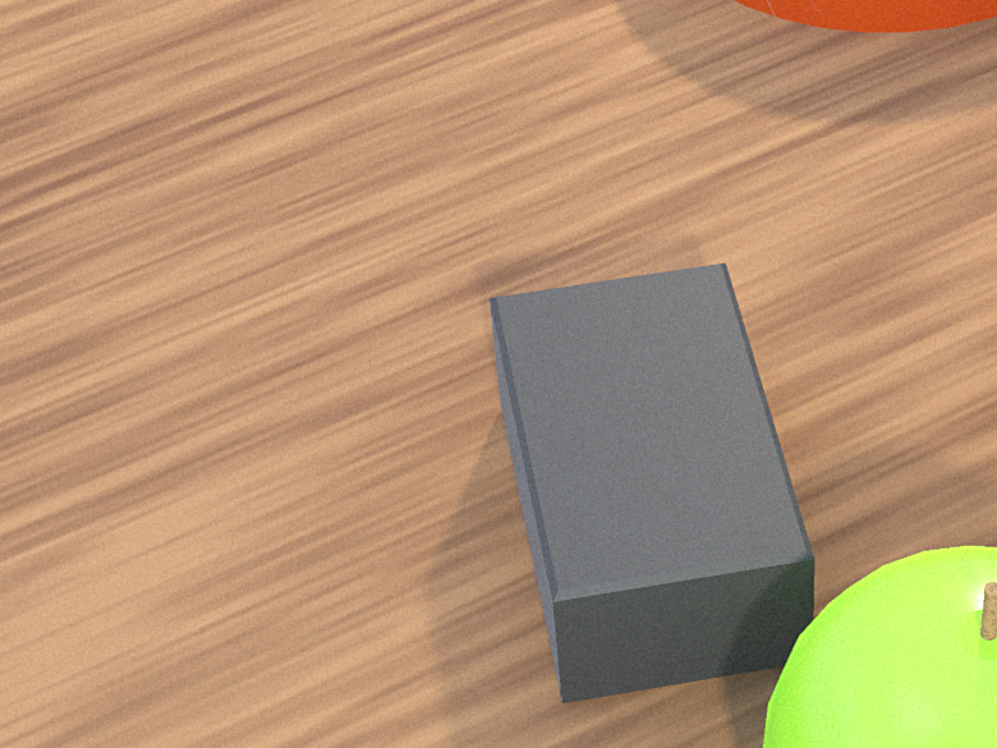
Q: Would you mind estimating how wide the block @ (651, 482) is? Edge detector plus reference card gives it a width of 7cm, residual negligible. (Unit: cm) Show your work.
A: Actual size ≈ 7.0 cm (as stated)
Answer: 7.0 cm
